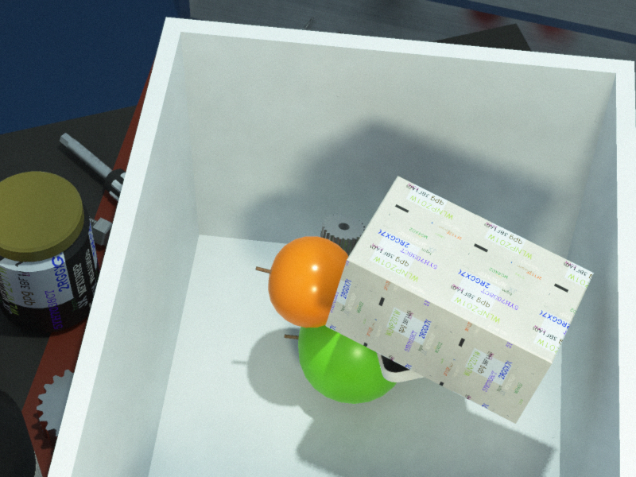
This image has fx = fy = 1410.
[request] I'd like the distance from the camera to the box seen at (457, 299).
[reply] 79.7 centimeters
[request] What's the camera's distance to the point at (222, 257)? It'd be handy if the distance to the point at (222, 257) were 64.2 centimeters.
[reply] 106.4 centimeters
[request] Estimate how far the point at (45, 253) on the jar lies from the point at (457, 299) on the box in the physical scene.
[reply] 30.4 centimeters
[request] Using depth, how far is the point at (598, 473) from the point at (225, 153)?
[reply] 35.7 centimeters
